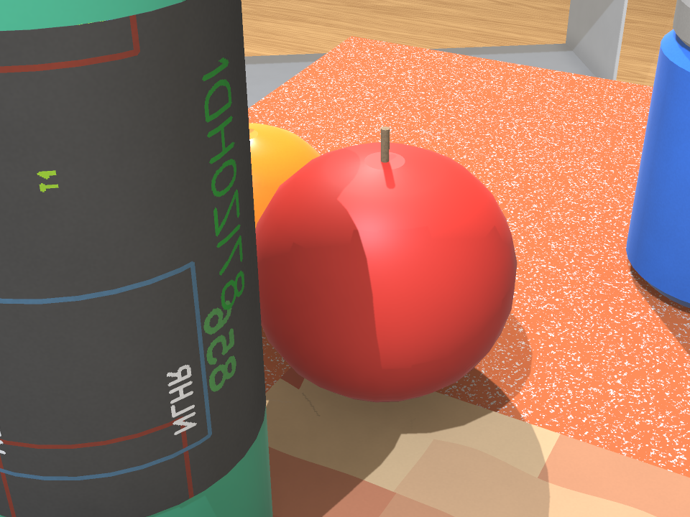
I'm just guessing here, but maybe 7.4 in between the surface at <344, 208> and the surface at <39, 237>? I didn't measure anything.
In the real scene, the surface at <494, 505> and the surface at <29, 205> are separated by 6.2 in, point to point.
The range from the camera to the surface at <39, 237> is 6.9 in.
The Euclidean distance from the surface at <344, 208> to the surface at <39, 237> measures 4.3 in.
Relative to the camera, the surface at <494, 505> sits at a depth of 10.7 in.
